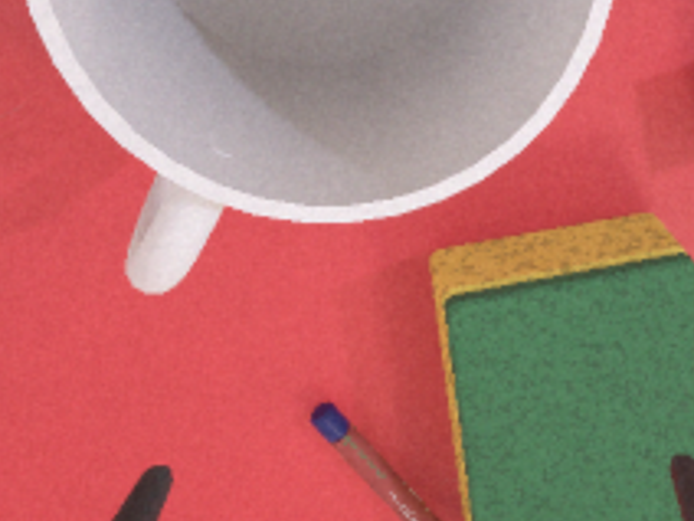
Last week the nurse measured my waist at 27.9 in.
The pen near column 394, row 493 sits 11.5 in from the camera.
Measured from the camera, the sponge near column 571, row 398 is 9.9 in away.
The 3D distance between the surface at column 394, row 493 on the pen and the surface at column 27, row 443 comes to 4.1 in.
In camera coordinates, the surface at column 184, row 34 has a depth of 8.3 in.
